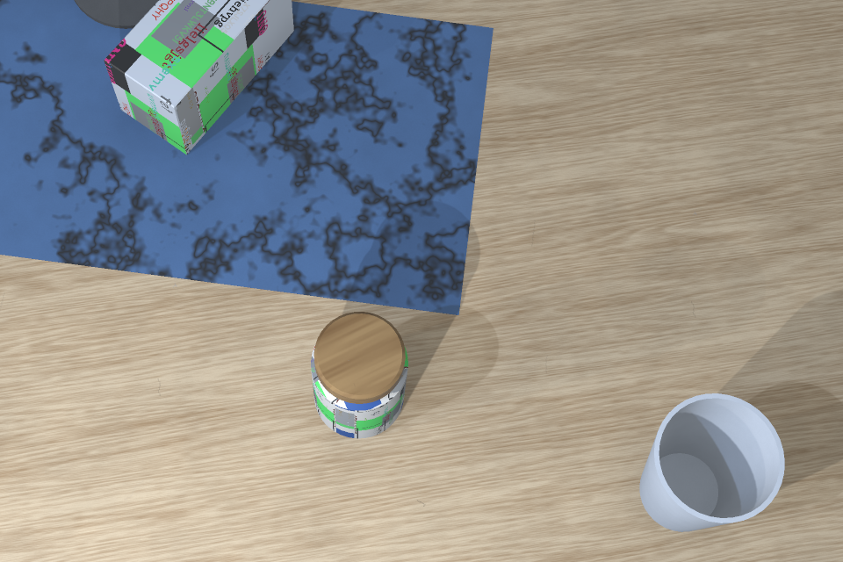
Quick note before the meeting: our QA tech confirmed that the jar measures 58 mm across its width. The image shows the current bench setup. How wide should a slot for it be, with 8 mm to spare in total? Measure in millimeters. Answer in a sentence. That comes to 66 mm.
